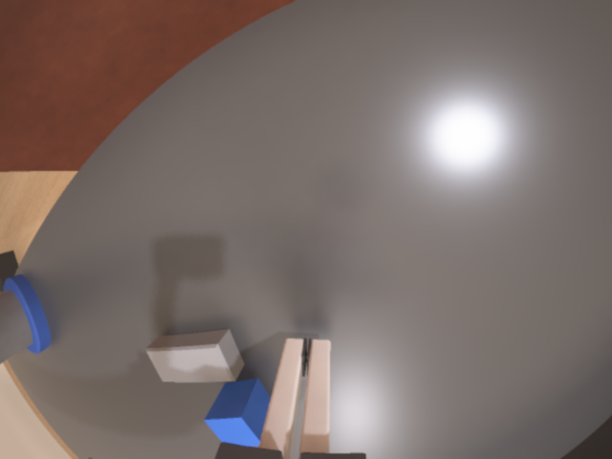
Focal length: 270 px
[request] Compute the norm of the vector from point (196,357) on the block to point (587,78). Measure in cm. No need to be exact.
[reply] 32 centimeters
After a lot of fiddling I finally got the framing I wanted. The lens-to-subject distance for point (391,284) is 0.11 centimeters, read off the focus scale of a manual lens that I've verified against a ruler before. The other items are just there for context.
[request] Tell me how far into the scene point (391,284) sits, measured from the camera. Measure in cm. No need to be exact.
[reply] Roughly 14 centimeters. The 0.11 centimeters figure must have the wrong number or unit.
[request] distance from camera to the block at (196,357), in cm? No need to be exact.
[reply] 13 centimeters
